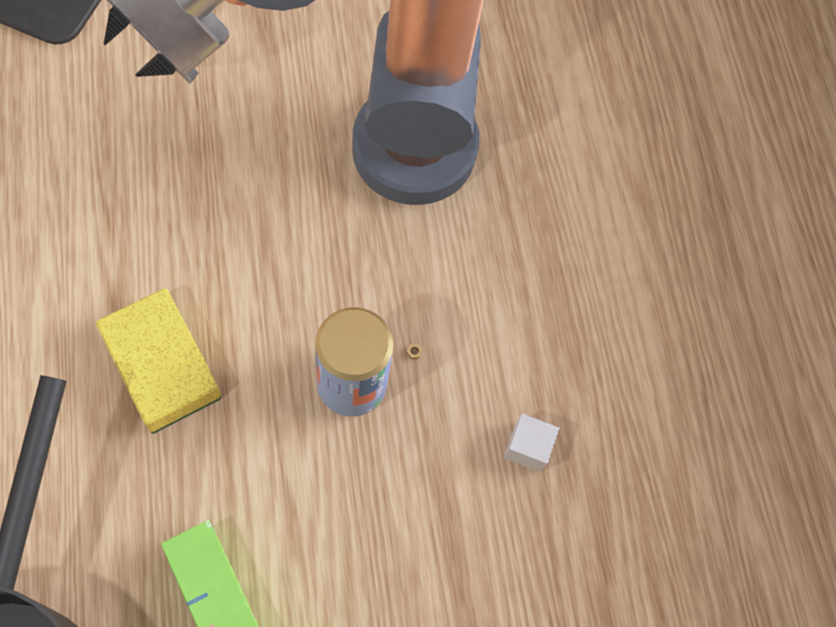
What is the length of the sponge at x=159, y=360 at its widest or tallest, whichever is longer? I make the sponge at x=159, y=360 about 11.8 cm.
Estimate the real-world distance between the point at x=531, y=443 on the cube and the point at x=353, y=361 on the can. 18.9 cm
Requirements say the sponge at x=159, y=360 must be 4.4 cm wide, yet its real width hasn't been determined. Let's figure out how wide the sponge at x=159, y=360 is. My estimate is 7.3 cm.
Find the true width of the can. Roughly 6.2 cm.
